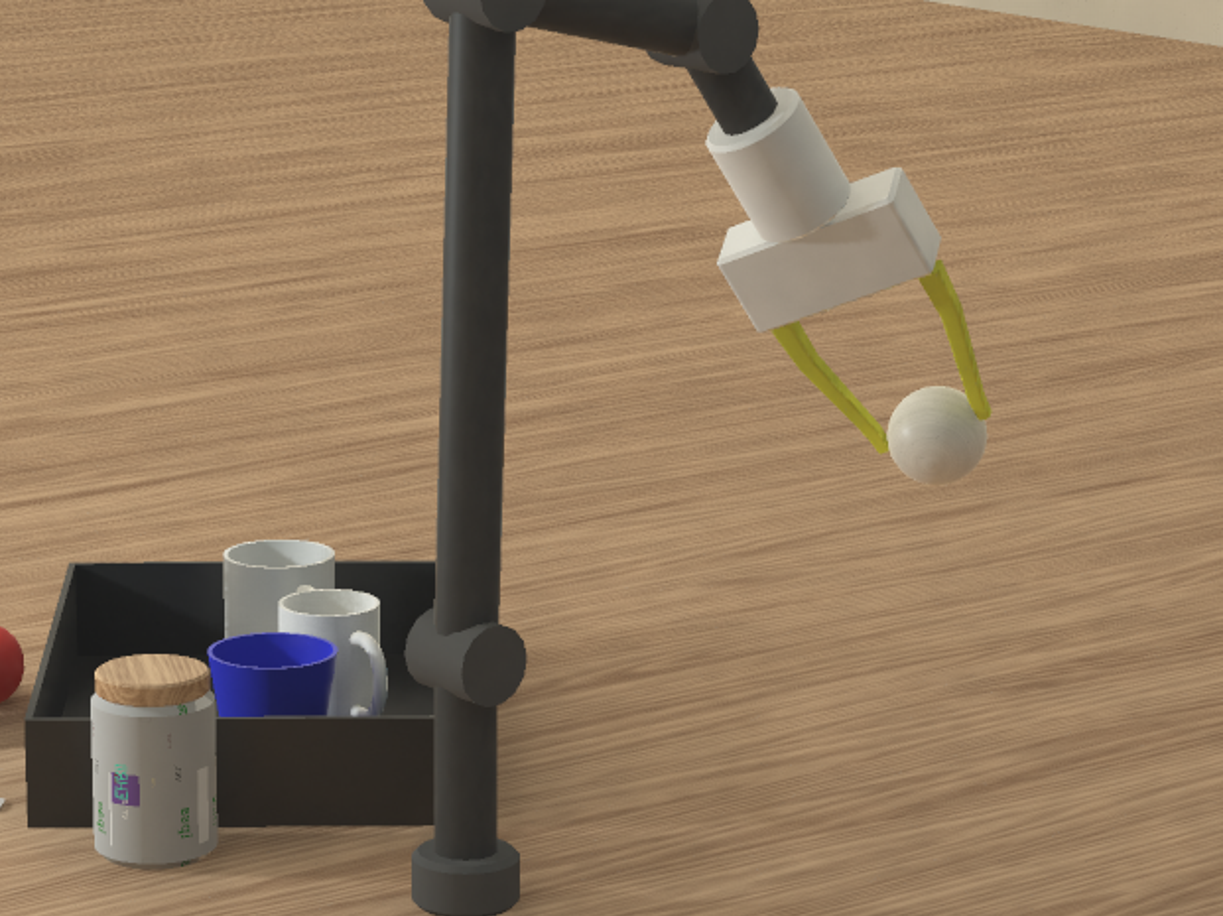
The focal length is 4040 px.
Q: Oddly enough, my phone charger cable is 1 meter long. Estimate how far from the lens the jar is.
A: It's roughly 2.57 meters from the lens.
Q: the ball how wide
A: 0.06 meters wide.
